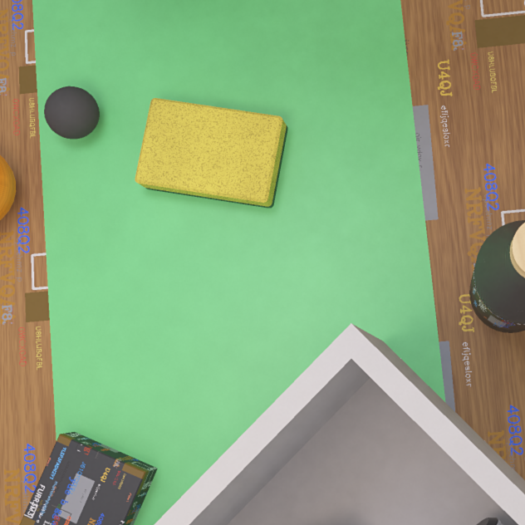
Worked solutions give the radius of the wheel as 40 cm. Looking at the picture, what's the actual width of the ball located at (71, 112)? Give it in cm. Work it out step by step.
Distance from the camera: about 66.0 cm
Edges: (44, 112), (99, 112)
Apparent size = 99 - 44 = 55 px
Focal length: about 880 px
Physical size = distance from the camera * apparent size / focal length = 66.0 * 55 / 880 = 4.1 cm
